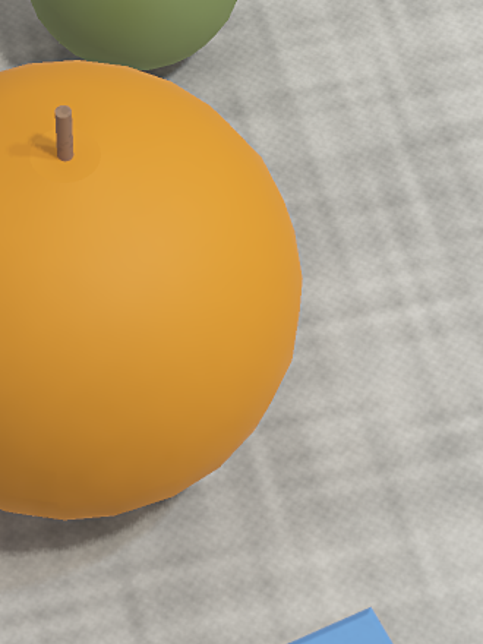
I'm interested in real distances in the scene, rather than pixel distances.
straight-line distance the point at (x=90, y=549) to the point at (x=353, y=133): 103 millimeters
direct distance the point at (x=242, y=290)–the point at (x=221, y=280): 4 millimeters
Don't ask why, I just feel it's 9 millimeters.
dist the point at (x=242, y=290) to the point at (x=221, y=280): 4 millimeters
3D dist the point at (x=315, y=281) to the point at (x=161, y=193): 80 millimeters
